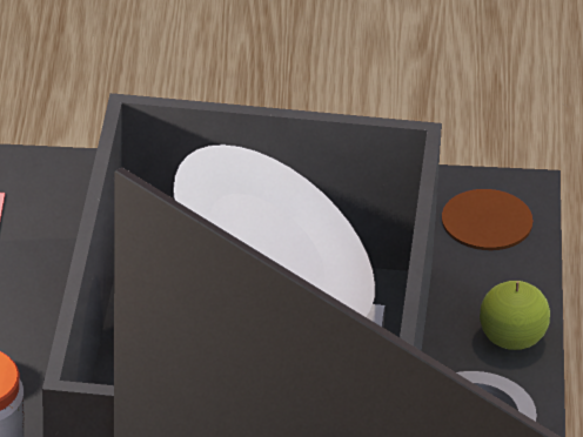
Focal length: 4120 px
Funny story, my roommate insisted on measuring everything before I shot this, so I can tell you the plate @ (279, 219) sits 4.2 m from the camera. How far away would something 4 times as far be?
16.8 m
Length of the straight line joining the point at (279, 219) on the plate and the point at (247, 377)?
approx. 0.5 m
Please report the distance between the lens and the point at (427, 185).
approx. 4.2 m
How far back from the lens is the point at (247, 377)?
approx. 3.8 m
